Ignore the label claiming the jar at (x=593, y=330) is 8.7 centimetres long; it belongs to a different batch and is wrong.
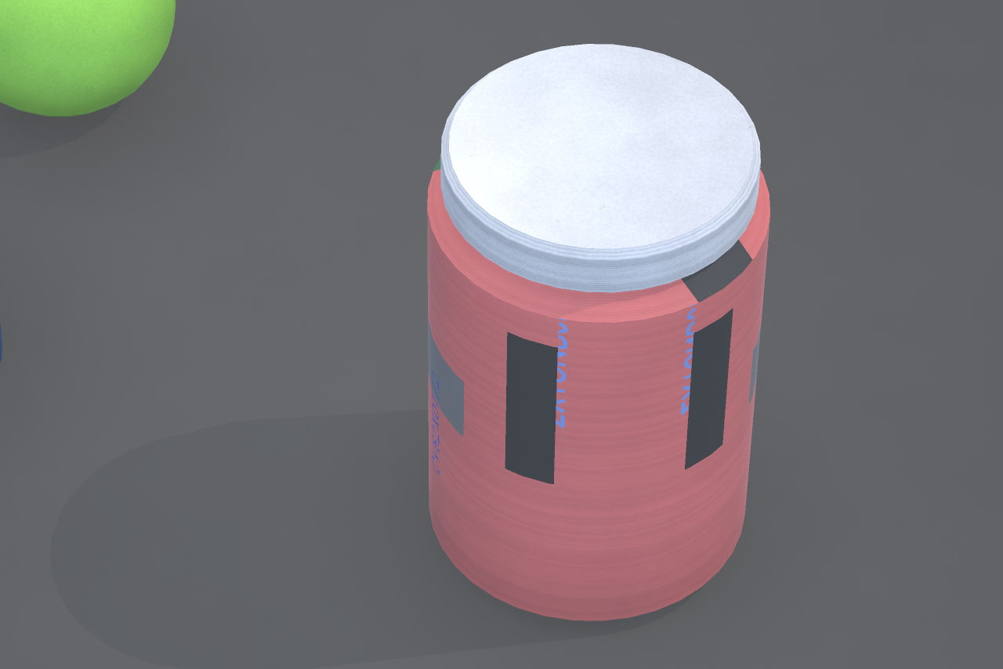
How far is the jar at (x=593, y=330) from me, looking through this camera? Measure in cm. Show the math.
True size ≈ 15.6 cm
Edges: (598, 44), (598, 620)
Size in the image = 620 - 44 = 576 px
Focal length ≈ 3700 px
Distance = focal length * true size / size in the image = 3700 * 15.6 / 576 = 100.2 cm
